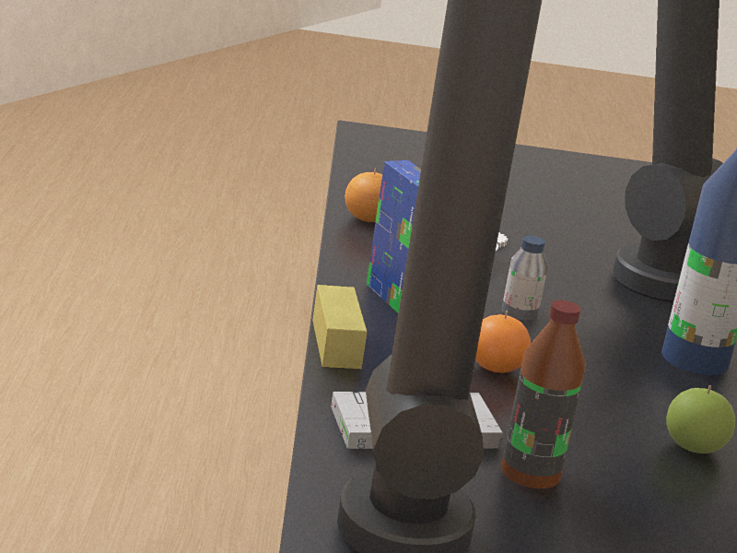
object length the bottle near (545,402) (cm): 20
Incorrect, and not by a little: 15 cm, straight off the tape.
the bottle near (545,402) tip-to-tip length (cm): 15
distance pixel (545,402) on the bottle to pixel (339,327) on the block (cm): 23
